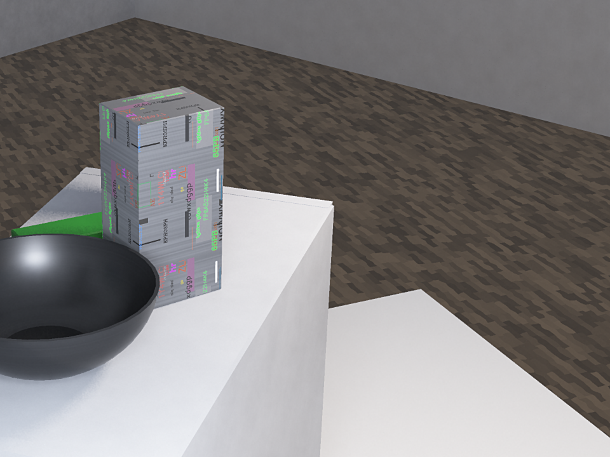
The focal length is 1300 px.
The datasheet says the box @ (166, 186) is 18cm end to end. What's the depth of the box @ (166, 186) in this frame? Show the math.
Real size = 18.0 cm (as stated)
Opposite edges: (161, 90), (166, 304)
Size in pixels = √((166 - 161)² + (304 - 90)²) = 214 px
Distance from the camera = focal length × real size / size in pixels = 1300 × 18.0 / 214 = 109.3 cm
